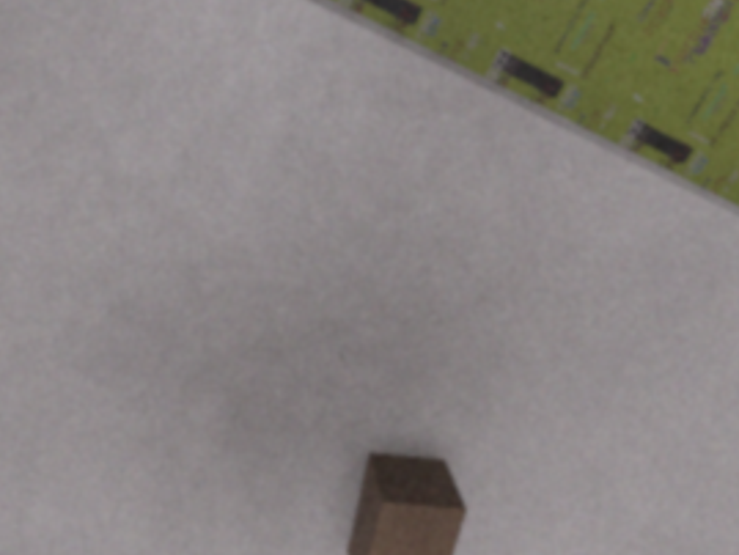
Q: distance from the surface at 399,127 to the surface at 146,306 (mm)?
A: 72 millimeters
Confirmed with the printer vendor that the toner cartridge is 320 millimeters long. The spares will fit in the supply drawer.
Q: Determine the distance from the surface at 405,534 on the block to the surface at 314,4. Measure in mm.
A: 125 millimeters
